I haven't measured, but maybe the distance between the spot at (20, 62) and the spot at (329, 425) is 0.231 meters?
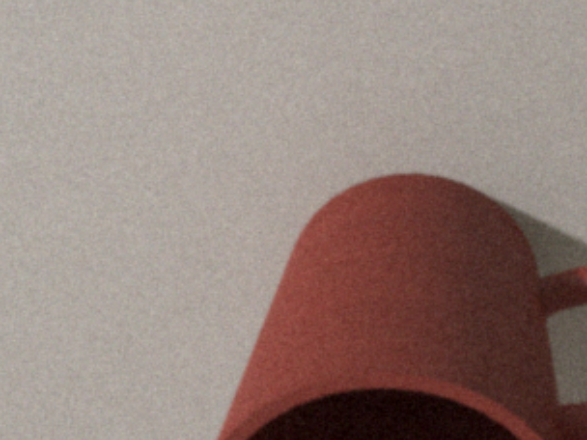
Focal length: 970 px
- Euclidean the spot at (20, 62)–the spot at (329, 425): 0.124 meters
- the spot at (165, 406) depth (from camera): 0.307 meters
